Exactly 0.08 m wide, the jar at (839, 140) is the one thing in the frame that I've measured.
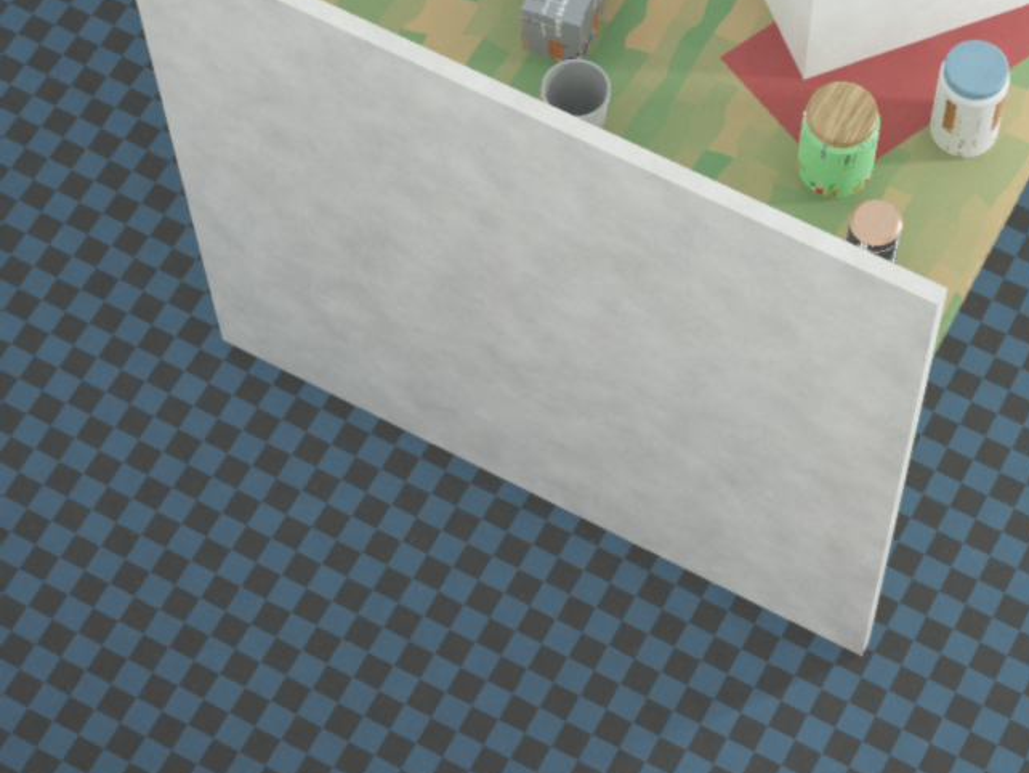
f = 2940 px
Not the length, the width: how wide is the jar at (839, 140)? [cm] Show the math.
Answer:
Real size ≈ 8.0 cm (as stated)
So the width is 8.0 cm.
